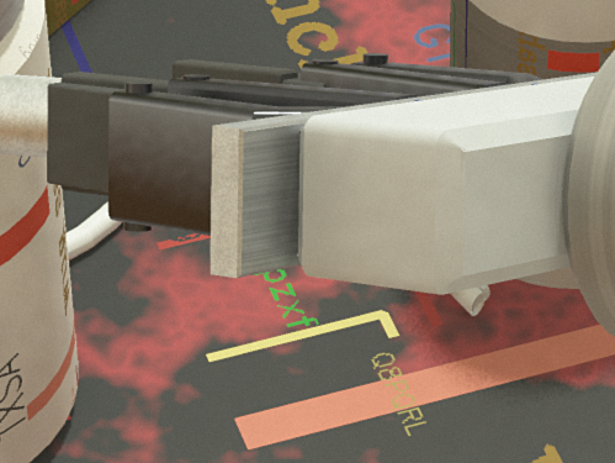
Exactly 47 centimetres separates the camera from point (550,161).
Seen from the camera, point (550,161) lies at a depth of 47 centimetres.
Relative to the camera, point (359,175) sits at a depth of 46 centimetres.
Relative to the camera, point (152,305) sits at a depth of 73 centimetres.
